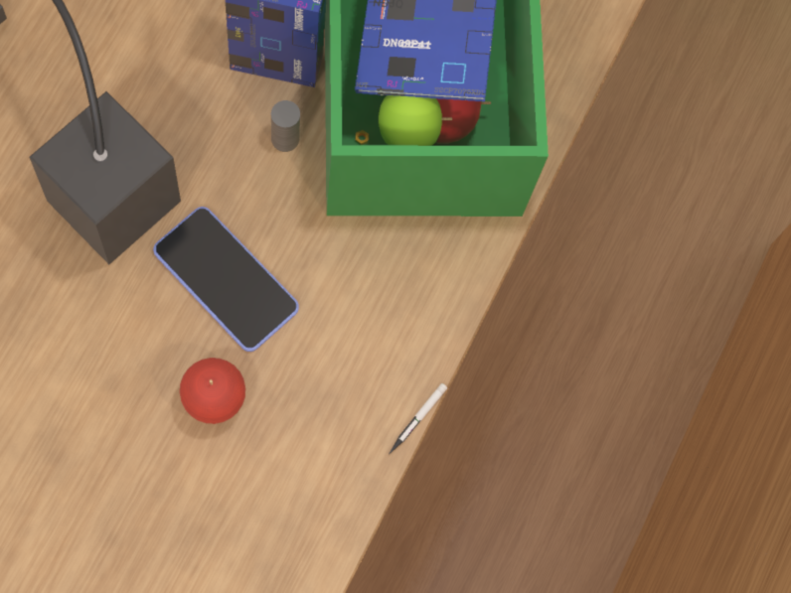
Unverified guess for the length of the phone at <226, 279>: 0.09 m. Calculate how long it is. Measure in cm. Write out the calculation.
Distance from the camera ≈ 162.9 cm
Edge pixels: (176, 225), (275, 331)
Span in the image = √((275 - 176)² + (331 - 225)²) = 145 px
Focal length ≈ 1630 px
Actual span = distance from the camera × span in the image / focal length = 162.9 × 145 / 1630 = 14.5 cm
